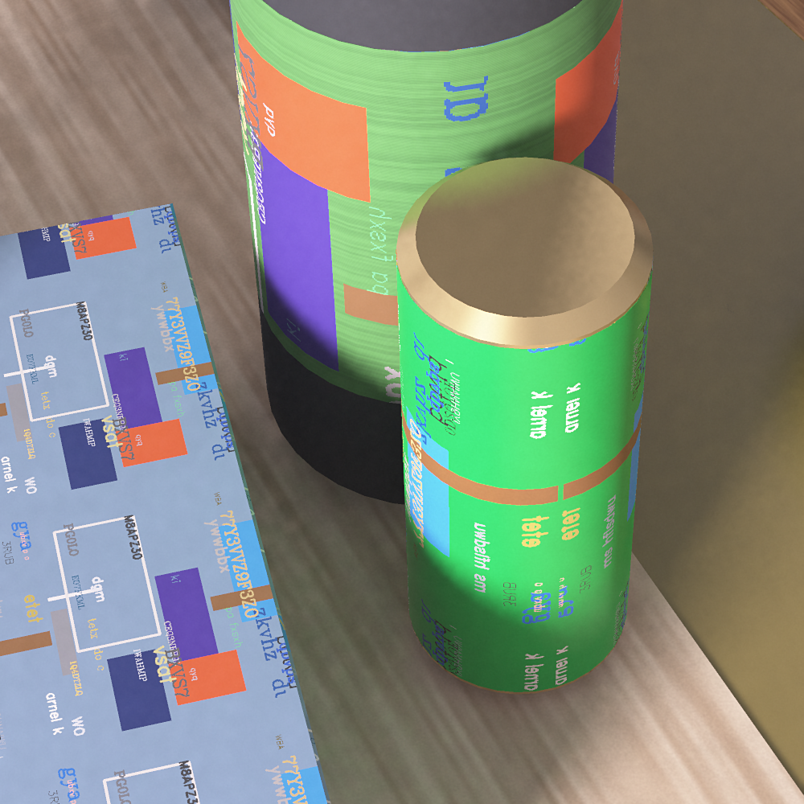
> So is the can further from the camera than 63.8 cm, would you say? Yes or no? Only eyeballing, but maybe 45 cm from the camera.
No
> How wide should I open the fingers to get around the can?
5.2 cm
